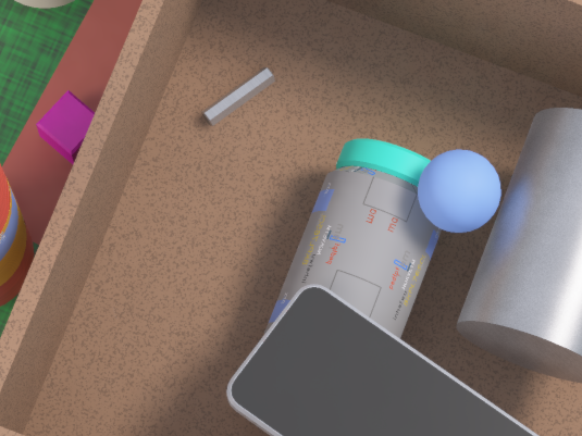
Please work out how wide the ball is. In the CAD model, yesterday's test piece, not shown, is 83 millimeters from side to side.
approximately 39 millimeters

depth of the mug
approximately 900 millimeters

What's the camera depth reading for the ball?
approximately 914 millimeters

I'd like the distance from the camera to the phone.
approximately 906 millimeters

